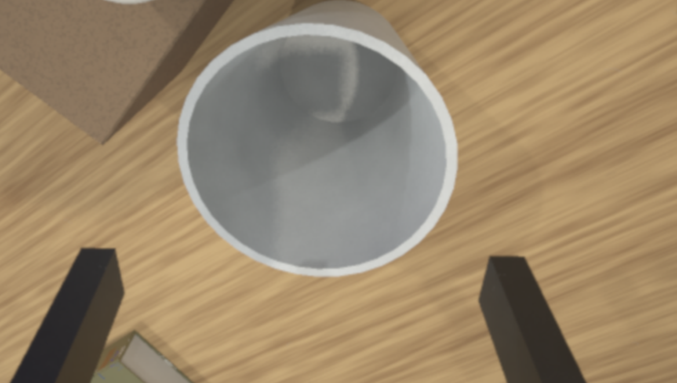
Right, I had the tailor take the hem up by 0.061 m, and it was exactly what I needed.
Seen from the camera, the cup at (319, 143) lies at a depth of 0.246 m.
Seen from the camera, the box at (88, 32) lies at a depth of 0.166 m.
